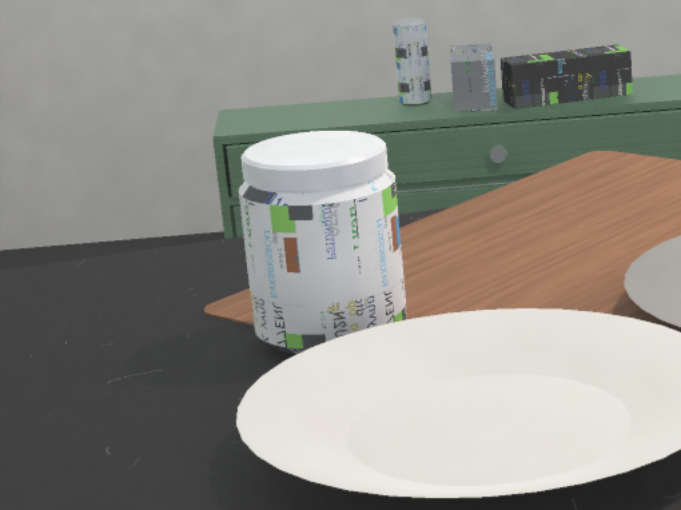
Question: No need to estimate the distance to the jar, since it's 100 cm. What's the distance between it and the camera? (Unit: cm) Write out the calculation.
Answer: Distance from the camera = 100.0 cm (as stated)
So the depth is 100.0 cm.
